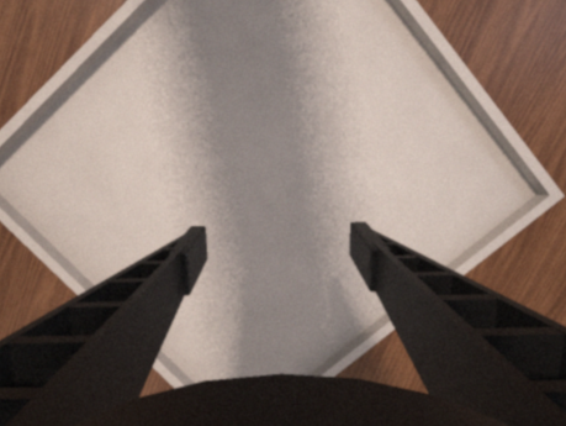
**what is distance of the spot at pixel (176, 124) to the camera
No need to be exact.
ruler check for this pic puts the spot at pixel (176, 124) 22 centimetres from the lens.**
22 centimetres

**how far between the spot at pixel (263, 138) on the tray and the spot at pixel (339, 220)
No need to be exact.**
7 centimetres

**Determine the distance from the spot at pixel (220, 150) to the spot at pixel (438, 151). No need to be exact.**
13 centimetres

